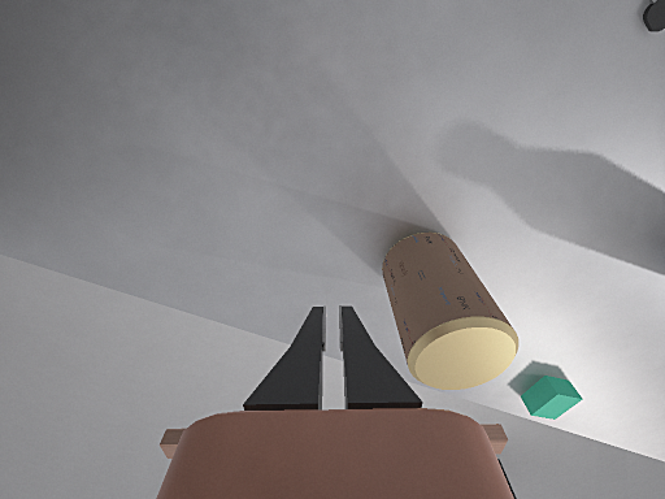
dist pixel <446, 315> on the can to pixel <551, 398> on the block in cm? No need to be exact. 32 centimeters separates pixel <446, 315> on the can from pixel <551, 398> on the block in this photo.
32 centimeters
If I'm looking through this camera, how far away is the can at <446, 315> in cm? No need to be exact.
19 centimeters
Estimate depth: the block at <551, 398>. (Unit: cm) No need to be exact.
39 centimeters
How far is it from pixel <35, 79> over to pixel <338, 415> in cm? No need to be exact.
27 centimeters
